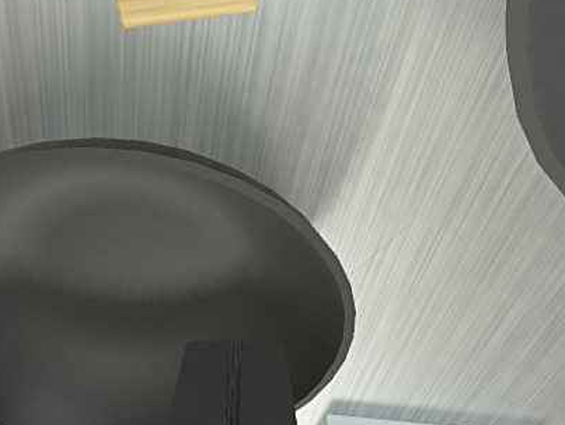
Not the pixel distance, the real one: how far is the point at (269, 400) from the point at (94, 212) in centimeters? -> 10
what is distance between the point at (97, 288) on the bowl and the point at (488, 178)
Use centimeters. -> 13
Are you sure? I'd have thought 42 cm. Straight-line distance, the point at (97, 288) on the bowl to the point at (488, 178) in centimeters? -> 13
